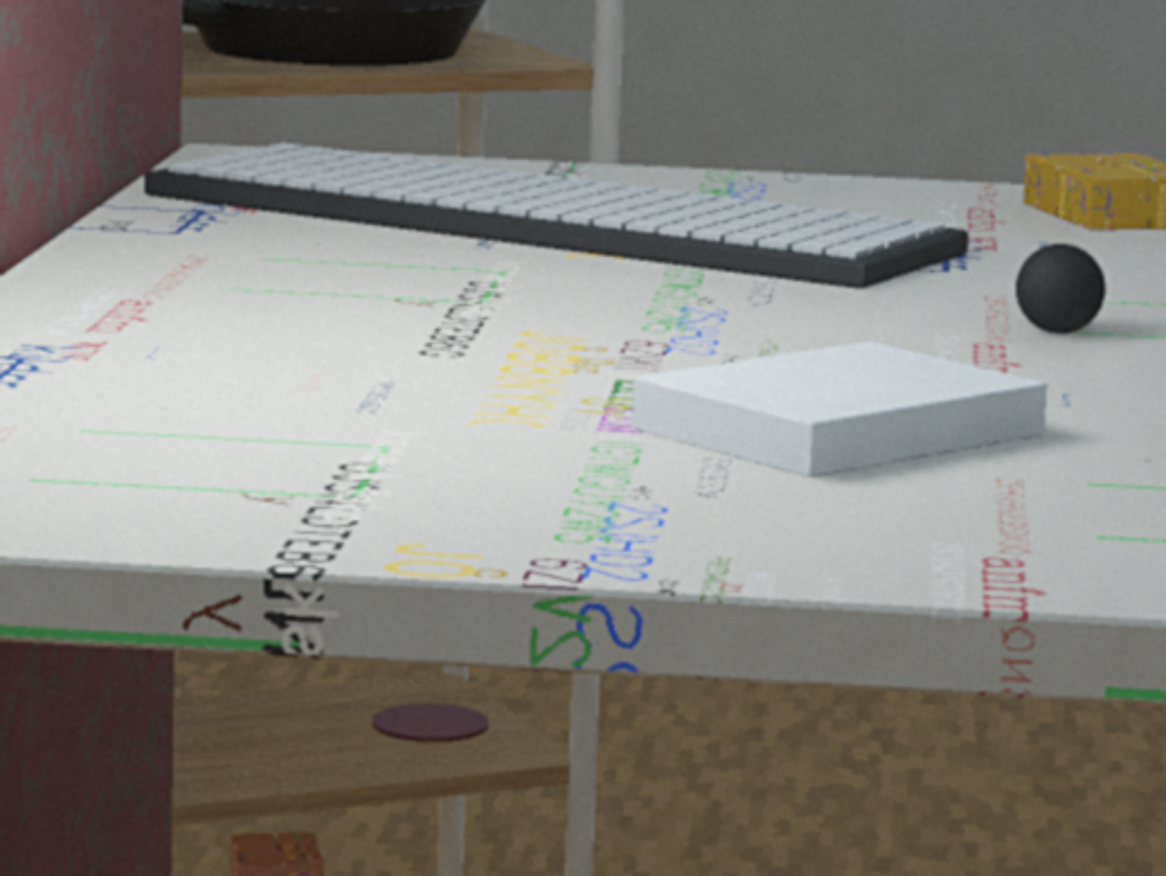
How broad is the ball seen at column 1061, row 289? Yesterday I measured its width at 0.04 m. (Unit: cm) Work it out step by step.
Physical size ~ 4.0 cm (your figure)
Answer: 4.0 cm
